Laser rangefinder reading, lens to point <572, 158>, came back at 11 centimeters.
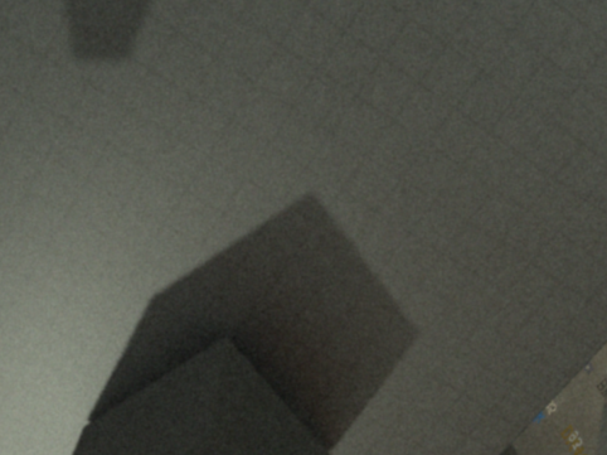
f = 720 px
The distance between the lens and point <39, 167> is 11 centimeters.
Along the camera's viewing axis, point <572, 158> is 11 centimeters out.
